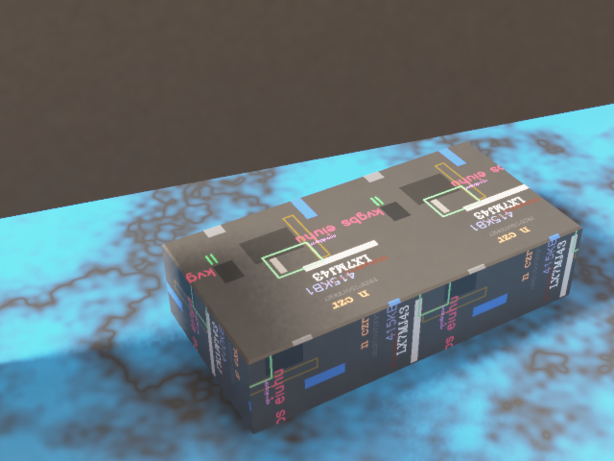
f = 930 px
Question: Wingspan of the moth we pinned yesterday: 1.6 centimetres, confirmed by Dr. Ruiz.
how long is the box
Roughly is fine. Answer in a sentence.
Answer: The true length of the box, not its pixel size, is 14 centimetres.

